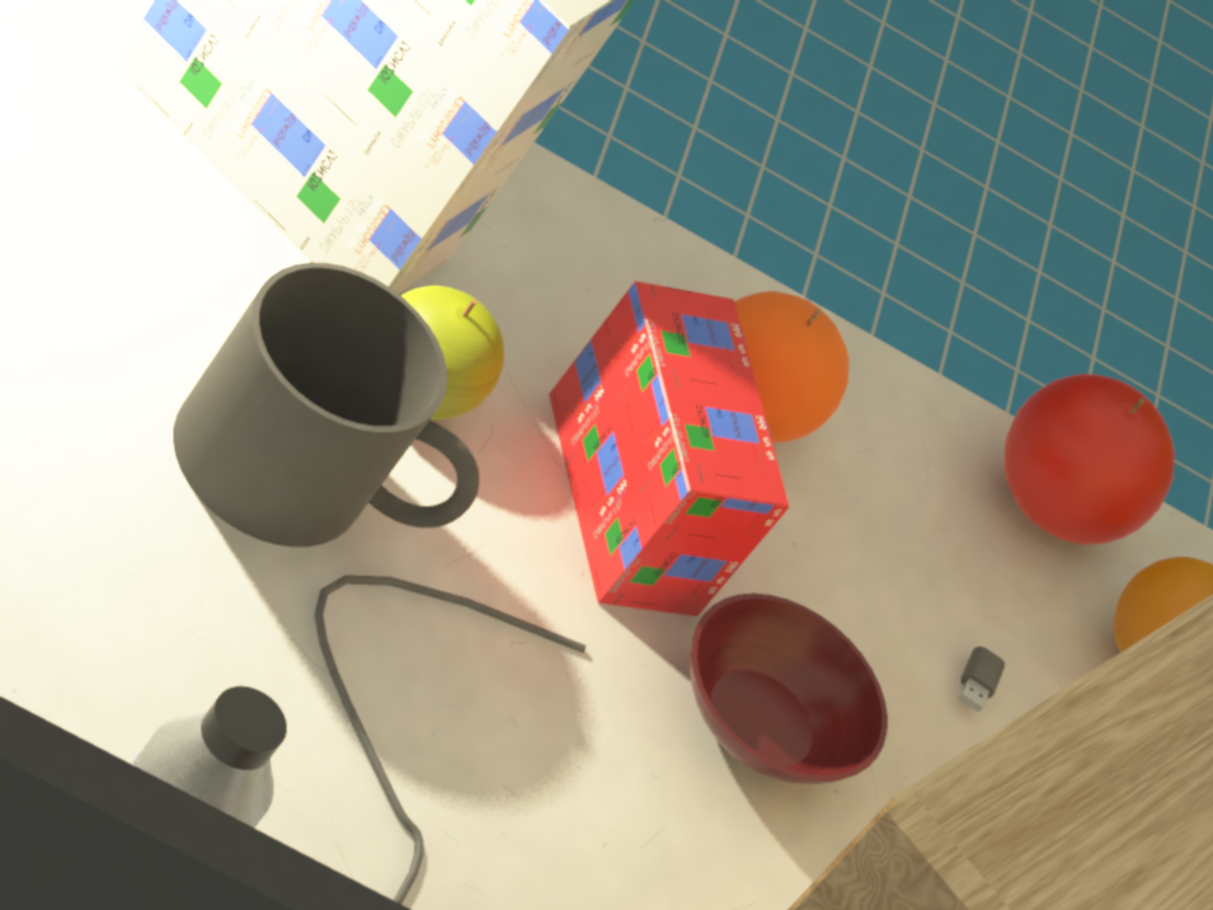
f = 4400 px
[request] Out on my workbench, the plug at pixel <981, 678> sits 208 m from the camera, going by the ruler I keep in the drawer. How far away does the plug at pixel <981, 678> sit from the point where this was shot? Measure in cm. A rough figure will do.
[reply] 208 m can't be right. It looks like about 208 cm.
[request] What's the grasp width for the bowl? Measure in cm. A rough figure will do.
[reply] 10 cm
